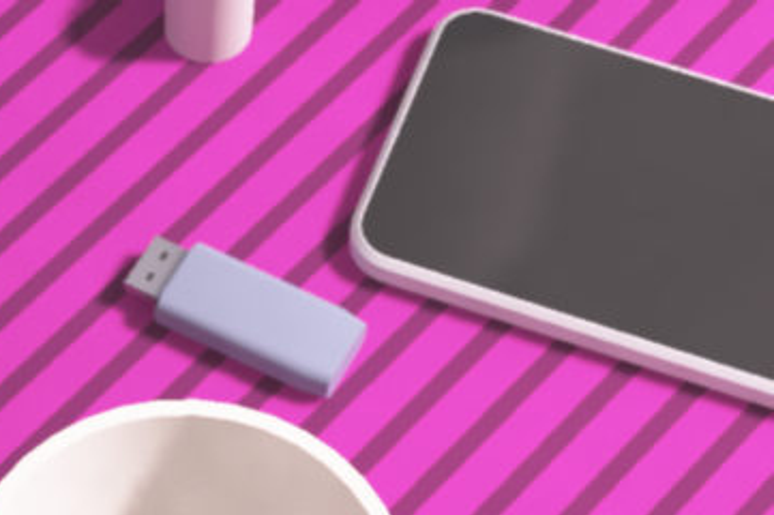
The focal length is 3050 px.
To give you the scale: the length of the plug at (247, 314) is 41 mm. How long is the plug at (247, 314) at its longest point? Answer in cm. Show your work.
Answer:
True size = 4.1 cm (from the question)
No estimate is needed, so the answer is 4.1 cm.
